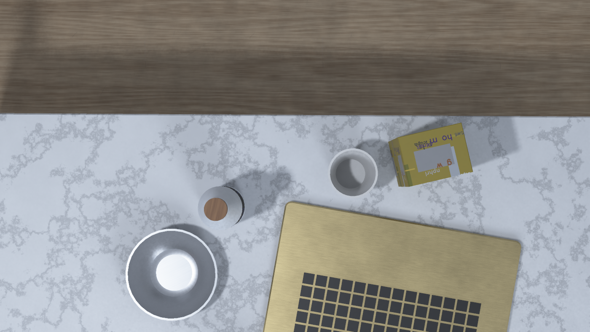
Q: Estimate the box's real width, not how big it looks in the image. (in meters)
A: In reality, the box is 0.07 meters wide.
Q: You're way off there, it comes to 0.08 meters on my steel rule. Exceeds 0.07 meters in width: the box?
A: yes
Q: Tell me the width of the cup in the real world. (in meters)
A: The width across the cup works out to 0.08 meters.
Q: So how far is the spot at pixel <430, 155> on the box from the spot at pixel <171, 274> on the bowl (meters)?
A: As the crow flies, the spot at pixel <430, 155> on the box to the spot at pixel <171, 274> on the bowl is 0.51 meters.
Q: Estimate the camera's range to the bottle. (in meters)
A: Relative to the camera, the bottle sits at a depth of 1.92 meters.
